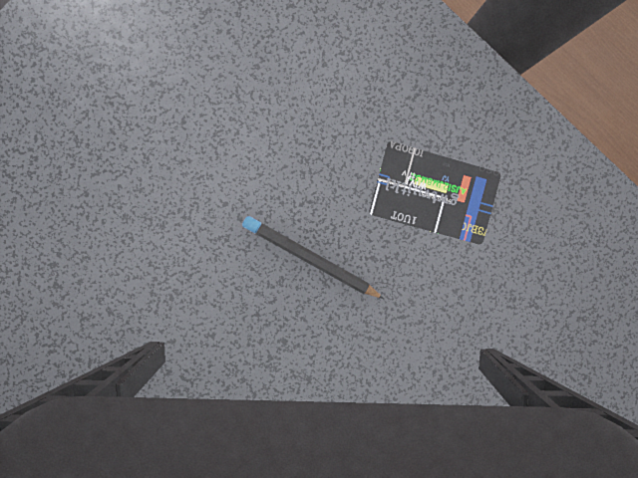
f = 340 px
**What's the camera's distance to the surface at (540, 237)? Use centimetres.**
25.1 cm

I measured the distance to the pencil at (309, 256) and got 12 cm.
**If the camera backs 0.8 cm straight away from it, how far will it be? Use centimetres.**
12.8 cm

